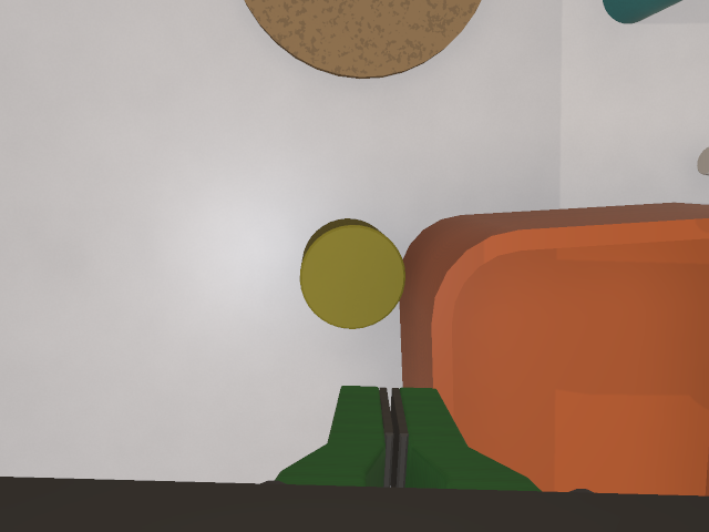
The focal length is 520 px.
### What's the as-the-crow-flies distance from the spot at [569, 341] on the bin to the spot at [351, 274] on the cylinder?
about 10.8 centimetres

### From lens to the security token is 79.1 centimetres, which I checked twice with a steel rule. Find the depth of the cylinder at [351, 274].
about 18.6 centimetres

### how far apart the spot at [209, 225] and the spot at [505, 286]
about 12.6 centimetres

